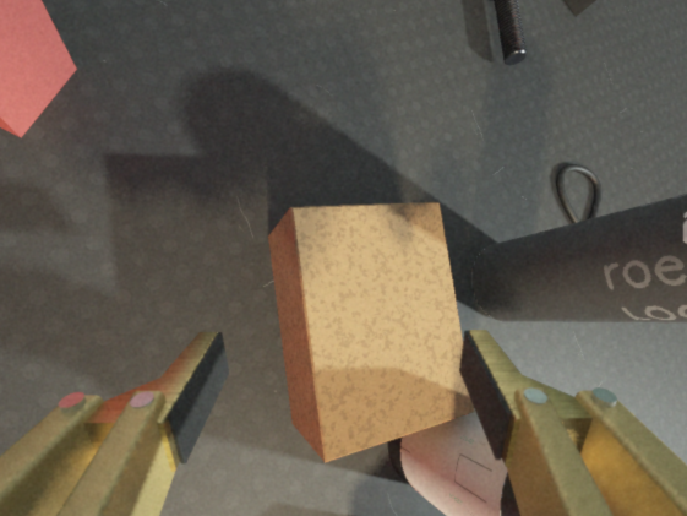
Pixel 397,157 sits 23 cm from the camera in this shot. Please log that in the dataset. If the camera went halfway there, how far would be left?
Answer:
11.5 cm
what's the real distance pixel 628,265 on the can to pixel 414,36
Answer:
20.2 cm
